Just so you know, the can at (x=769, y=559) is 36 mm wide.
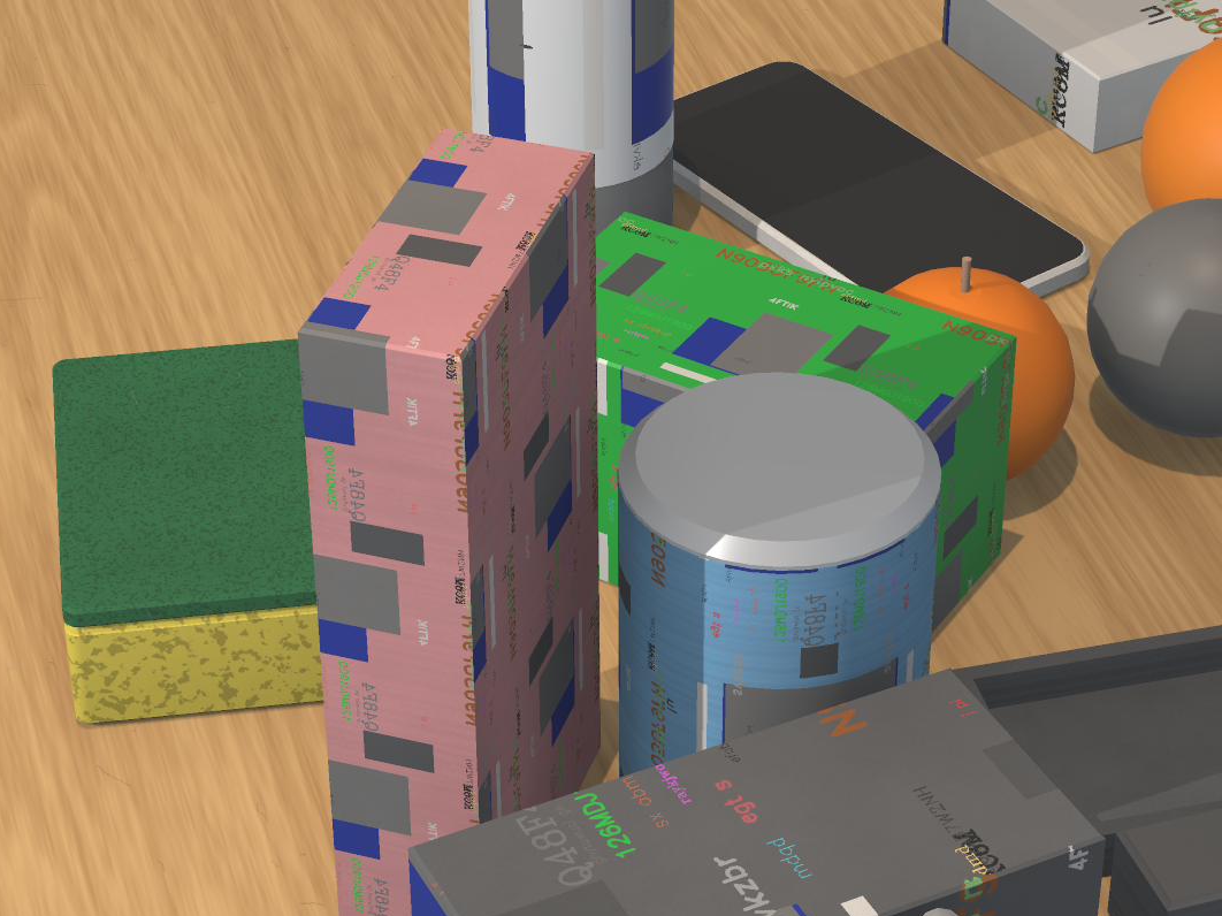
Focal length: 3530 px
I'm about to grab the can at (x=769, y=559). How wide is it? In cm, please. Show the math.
Real size ~ 3.6 cm (given)
There's nothing to calculate: the width is 3.6 cm.
